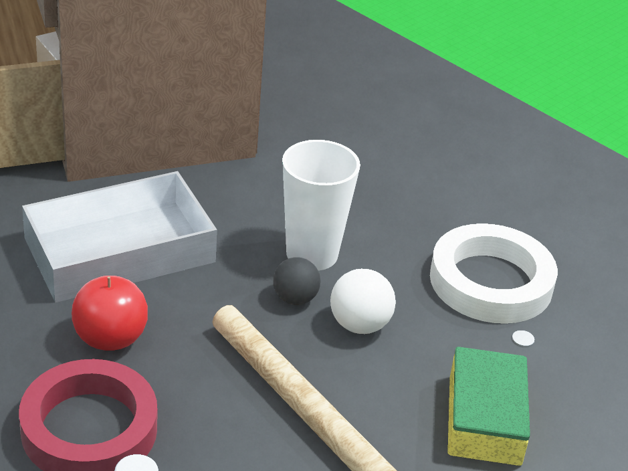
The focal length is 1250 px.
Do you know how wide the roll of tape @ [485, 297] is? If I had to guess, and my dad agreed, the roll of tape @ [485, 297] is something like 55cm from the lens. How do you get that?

Distance from the camera ≈ 114.1 cm
Edge pixels: (432, 258), (553, 288)
Size in pixels = sqrt((553 - 432)^2 + (288 - 258)^2) = 125 px
True size = distance from the camera * size in pixels / focal length = 114.1 * 125 / 1250 = 11.4 cm
